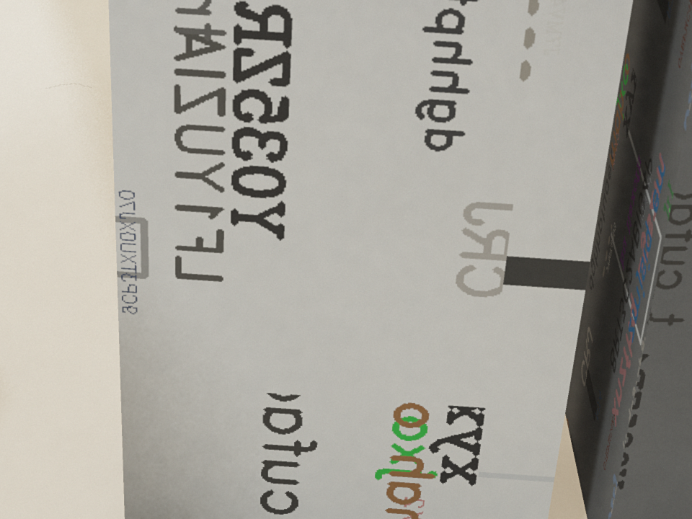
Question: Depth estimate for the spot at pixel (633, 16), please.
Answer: 389mm.

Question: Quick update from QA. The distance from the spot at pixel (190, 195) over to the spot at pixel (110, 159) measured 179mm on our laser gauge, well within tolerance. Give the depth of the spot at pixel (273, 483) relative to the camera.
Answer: 413mm.

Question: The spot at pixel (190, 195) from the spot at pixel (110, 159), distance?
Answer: 179mm.

